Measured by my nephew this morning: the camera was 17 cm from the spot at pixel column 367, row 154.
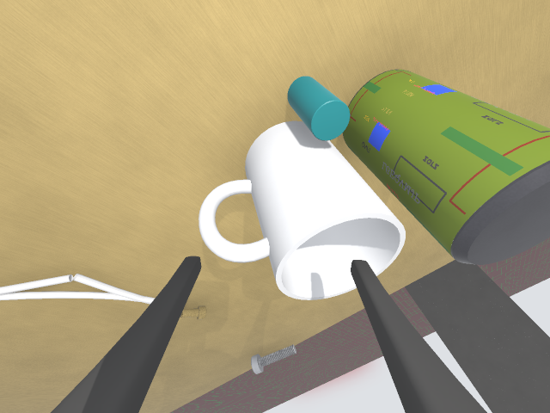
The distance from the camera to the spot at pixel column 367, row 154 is 17 cm.
